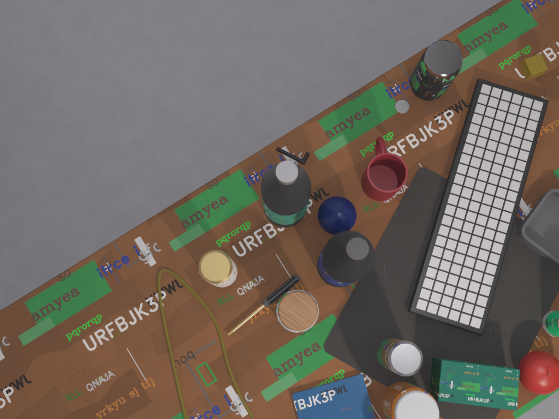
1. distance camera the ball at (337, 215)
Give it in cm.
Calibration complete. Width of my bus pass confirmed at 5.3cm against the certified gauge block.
Around 118cm.
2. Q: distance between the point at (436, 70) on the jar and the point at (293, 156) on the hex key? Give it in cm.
Around 28cm.
